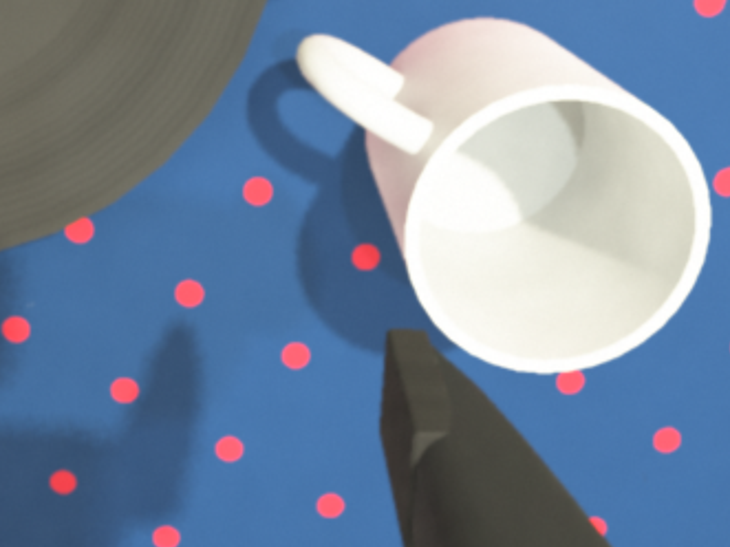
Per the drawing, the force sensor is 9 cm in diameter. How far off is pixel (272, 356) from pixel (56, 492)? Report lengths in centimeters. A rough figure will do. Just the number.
10
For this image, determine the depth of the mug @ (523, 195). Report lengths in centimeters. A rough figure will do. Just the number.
40
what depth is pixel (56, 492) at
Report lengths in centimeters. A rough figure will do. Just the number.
43
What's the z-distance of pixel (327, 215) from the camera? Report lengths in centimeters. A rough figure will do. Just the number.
40
